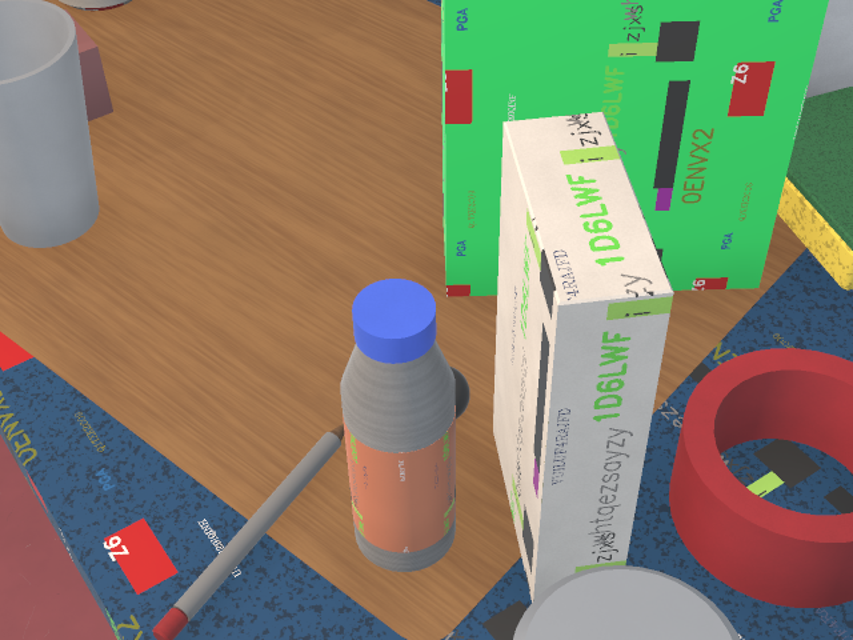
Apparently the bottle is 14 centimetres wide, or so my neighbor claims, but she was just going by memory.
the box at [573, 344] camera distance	41 centimetres
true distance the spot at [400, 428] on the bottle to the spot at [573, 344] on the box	9 centimetres
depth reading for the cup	62 centimetres
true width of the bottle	4 centimetres
